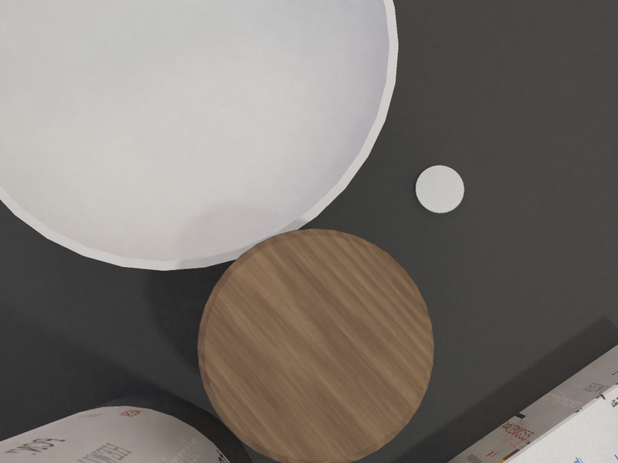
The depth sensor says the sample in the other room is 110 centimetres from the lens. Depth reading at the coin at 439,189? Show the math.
Actual size ≈ 1.9 cm
Edge pixels: (417, 178), (461, 200)
Size in pixels = √((461 - 417)² + (200 - 178)²) = 49 px
Focal length ≈ 730 px
Distance = focal length · actual size / size in pixels = 730 · 1.9 / 49 = 28.3 cm
